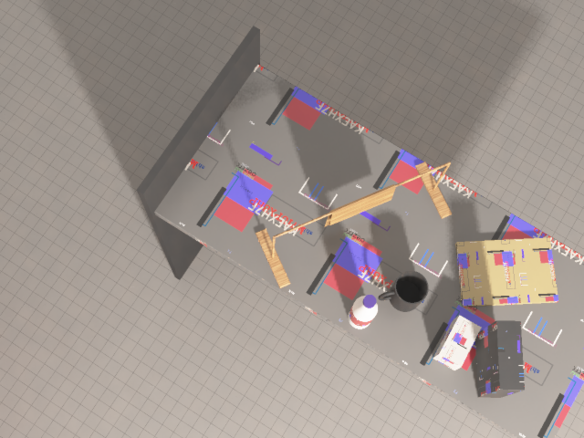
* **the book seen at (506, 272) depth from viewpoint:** 2.36 metres
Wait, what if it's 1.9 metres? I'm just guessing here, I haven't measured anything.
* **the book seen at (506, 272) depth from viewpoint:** 2.36 metres
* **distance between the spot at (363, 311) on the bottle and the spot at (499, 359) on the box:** 0.33 metres
